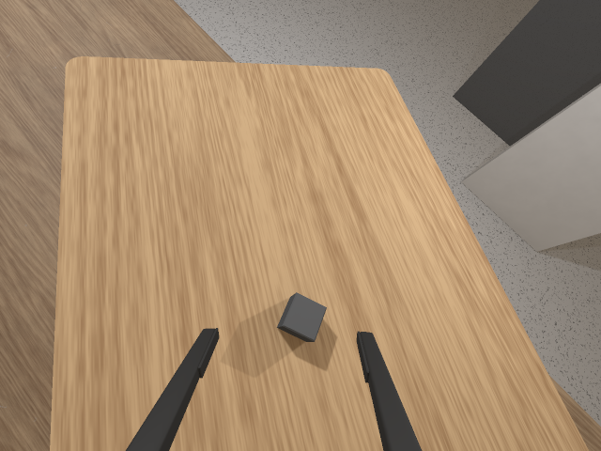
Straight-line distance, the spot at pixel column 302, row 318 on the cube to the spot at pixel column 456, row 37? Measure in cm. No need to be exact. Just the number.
272
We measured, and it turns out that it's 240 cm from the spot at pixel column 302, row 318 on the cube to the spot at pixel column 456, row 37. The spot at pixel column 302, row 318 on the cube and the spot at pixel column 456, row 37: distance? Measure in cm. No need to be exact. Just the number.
240
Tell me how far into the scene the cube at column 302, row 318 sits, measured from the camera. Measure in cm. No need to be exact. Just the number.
19
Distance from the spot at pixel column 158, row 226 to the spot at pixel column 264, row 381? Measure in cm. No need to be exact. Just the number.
15
